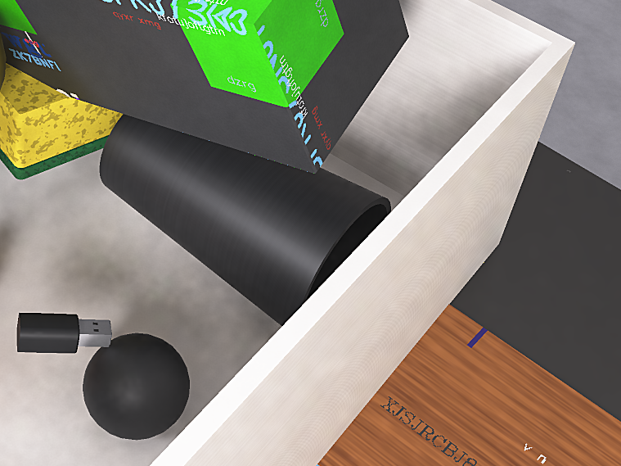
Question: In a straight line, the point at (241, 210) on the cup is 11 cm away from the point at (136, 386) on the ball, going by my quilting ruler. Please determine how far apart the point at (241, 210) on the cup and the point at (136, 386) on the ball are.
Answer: 11 cm

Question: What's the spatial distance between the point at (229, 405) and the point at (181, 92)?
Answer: 18 cm

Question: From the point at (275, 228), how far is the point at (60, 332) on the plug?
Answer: 12 cm

